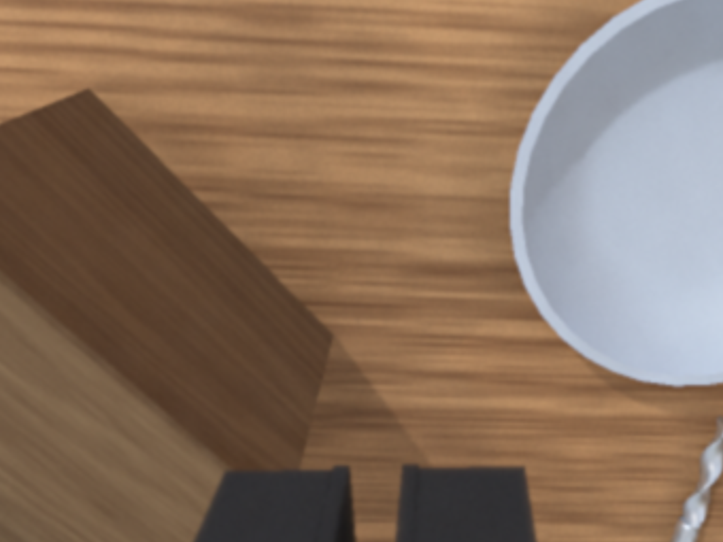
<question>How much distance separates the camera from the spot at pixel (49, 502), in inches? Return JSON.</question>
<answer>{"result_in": 6.1}</answer>
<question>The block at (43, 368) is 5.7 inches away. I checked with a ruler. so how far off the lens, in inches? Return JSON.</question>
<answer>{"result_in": 5.7}</answer>
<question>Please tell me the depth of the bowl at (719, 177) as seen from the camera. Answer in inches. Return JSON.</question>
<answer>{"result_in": 8}</answer>
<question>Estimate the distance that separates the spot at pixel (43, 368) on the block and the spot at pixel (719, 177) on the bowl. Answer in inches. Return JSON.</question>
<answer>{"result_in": 6.5}</answer>
